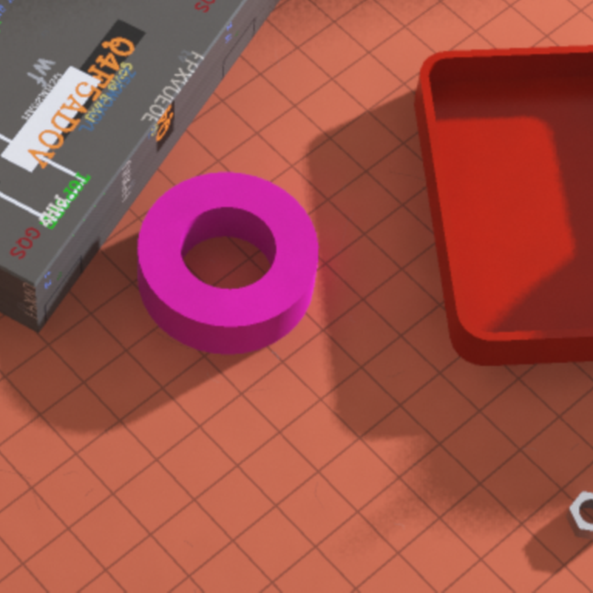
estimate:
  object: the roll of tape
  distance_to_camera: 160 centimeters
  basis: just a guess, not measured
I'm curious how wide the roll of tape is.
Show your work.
Depth: about 67.9 cm
Edges: (138, 263), (317, 263)
Size in pixels = 317 - 138 = 179 px
Focal length: about 2050 px
Actual size = depth * size in pixels / focal length = 67.9 * 179 / 2050 = 5.9 cm
